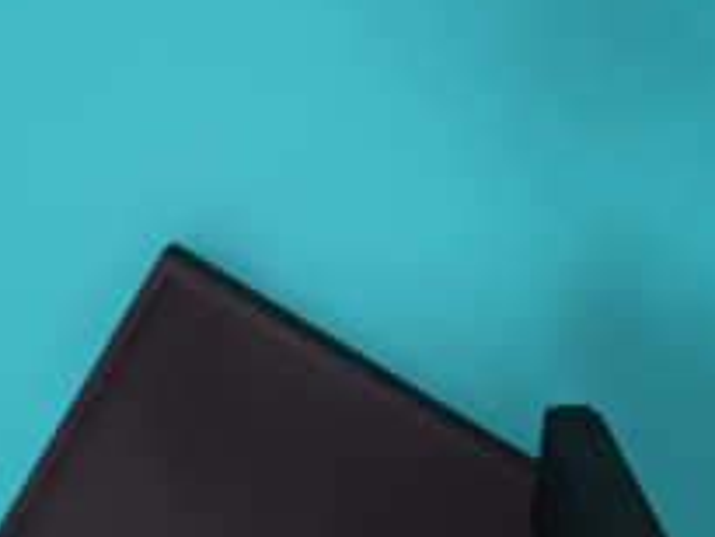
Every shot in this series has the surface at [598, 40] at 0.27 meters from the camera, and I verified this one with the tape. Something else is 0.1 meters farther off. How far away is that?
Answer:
0.37 meters
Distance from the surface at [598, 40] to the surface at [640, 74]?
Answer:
0.012 meters
